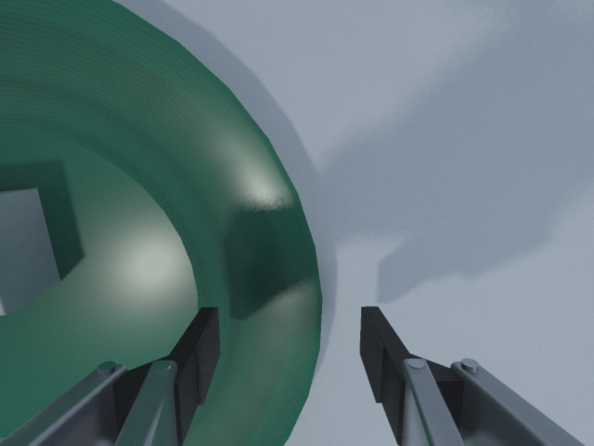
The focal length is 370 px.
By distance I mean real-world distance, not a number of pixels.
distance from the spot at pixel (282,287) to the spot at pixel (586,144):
6 inches
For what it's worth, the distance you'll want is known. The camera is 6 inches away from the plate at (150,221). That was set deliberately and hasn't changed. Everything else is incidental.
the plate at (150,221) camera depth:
6 inches
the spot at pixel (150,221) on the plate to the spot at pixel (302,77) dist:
3 inches
